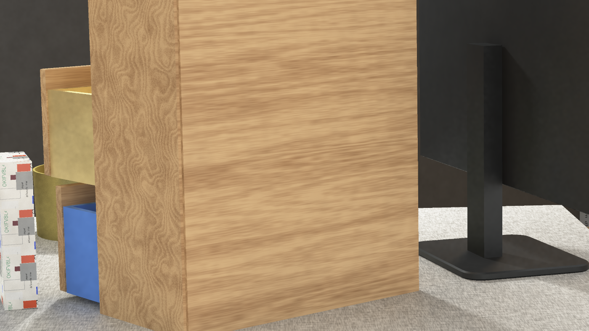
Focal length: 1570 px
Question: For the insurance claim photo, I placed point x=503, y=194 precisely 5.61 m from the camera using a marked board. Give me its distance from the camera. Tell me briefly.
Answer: The stated value is 5.61 m.

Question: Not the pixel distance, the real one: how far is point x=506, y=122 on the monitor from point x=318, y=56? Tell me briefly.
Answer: I get 0.35 m.

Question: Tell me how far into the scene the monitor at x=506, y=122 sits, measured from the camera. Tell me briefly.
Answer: The depth is 2.02 m.

